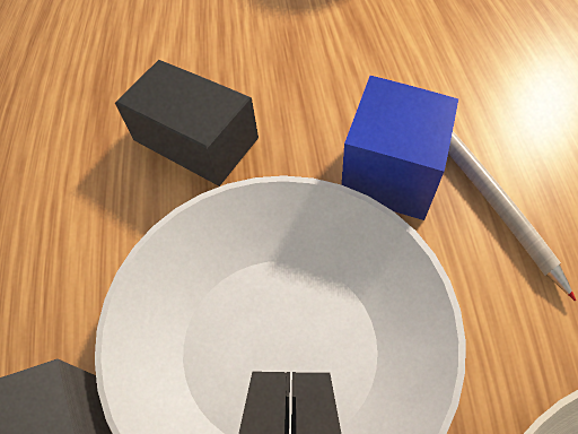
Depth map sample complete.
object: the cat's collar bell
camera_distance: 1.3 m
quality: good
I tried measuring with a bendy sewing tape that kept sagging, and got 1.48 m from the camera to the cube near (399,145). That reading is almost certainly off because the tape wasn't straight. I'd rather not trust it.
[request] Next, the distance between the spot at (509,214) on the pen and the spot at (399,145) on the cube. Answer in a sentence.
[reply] A string stretched from the spot at (509,214) on the pen to the spot at (399,145) on the cube would measure 0.07 m.
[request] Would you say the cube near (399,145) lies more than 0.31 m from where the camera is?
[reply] no
